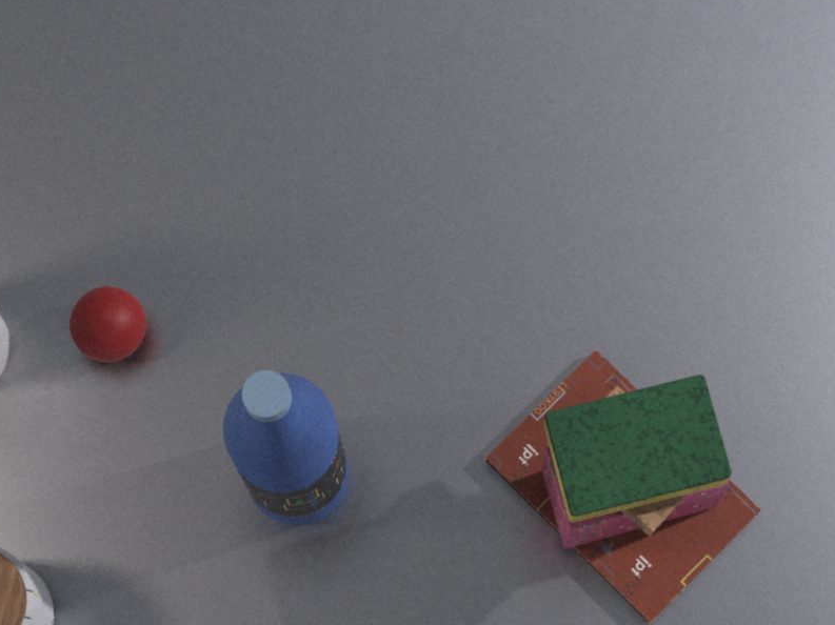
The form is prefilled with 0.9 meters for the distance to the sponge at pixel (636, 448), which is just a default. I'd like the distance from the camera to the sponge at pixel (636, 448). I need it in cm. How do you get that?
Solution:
True size ≈ 11.4 cm
Edges: (555, 468), (719, 427)
Size in the image = sqrt((719 - 555)^2 + (468 - 427)^2) = 169 px
Focal length ≈ 2420 px
Distance from the camera = focal length * true size / size in the image = 2420 * 11.4 / 169 = 163.2 cm
